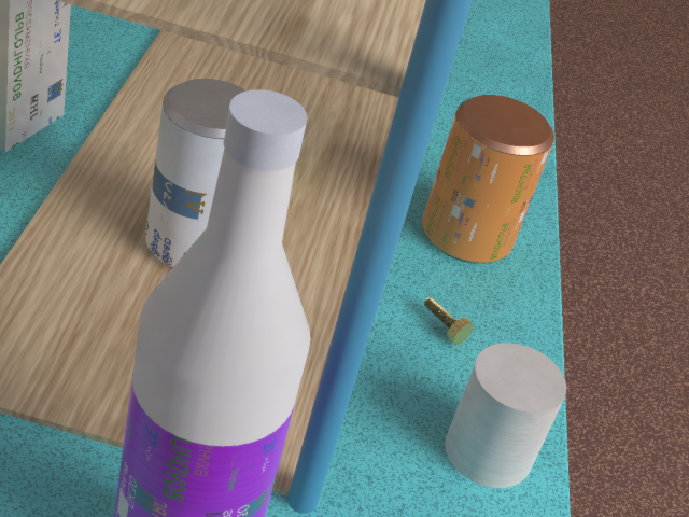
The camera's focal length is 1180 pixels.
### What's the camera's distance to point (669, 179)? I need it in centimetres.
It's about 234.9cm away.

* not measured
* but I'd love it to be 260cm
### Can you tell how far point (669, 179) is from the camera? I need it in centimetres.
234.9cm from the camera.

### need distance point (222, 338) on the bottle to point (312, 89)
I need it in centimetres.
Somewhere around 57.4cm.

